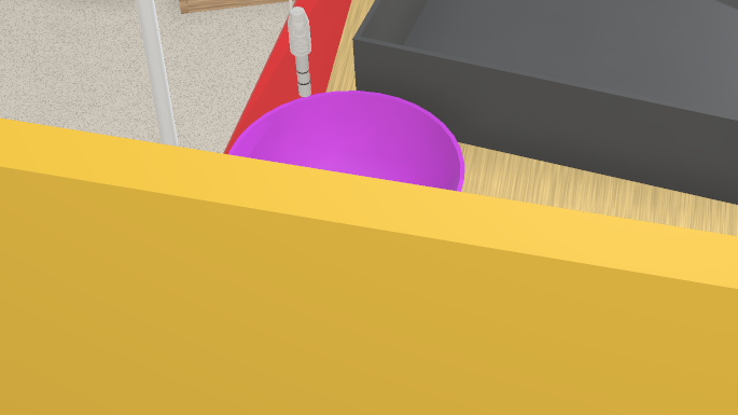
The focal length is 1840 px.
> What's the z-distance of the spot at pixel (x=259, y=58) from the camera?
Roughly 109.1 inches from the viewpoint.
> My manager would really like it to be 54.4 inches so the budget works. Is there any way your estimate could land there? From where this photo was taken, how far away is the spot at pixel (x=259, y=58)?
Close to 109.1 inches.
